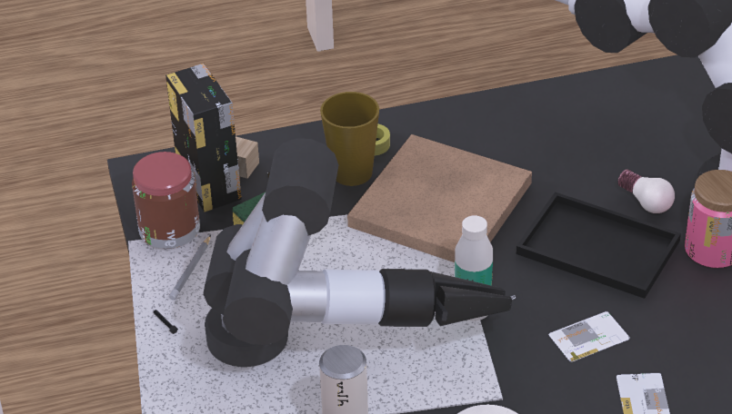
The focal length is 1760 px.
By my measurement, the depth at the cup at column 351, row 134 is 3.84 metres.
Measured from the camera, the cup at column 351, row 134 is 3.84 metres away.
